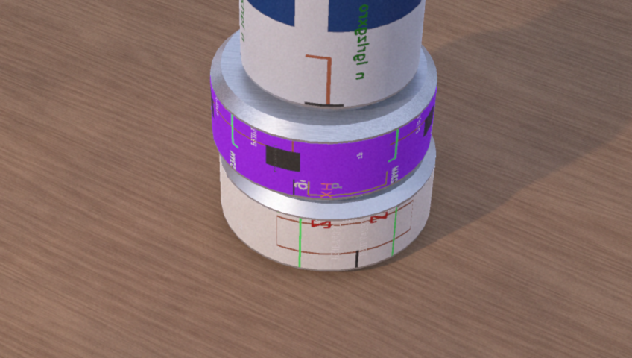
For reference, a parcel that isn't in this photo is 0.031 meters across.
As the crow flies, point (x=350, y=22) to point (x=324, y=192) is 0.068 meters.
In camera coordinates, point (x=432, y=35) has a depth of 0.59 meters.
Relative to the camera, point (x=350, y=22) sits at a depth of 0.398 meters.
